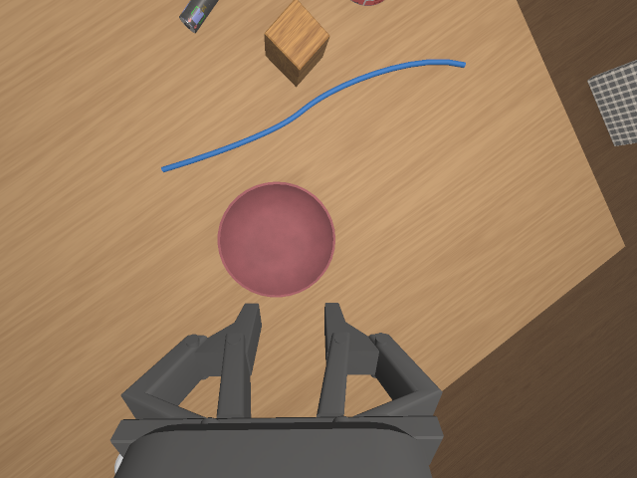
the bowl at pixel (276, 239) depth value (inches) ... 15.1
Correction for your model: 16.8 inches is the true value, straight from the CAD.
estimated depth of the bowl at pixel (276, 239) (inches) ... 16.8
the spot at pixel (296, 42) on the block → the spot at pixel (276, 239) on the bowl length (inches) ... 10.2
